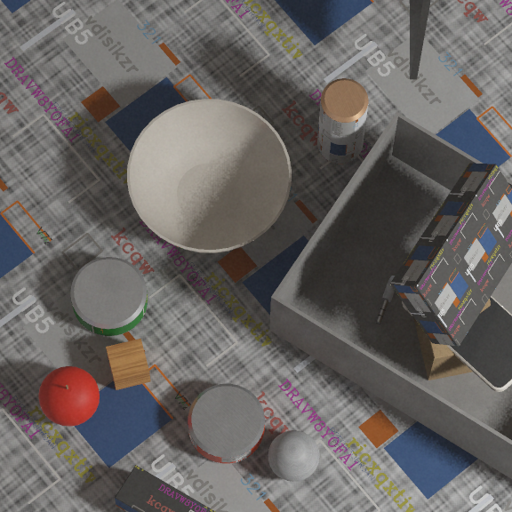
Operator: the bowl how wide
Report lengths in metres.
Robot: around 0.18 m
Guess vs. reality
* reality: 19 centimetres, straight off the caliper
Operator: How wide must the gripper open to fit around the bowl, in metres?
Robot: 0.19 m
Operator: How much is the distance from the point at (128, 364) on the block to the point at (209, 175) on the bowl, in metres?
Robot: around 0.27 m
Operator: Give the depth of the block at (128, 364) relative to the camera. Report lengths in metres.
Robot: around 2.87 m
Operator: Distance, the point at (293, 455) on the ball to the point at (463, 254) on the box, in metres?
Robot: around 0.3 m
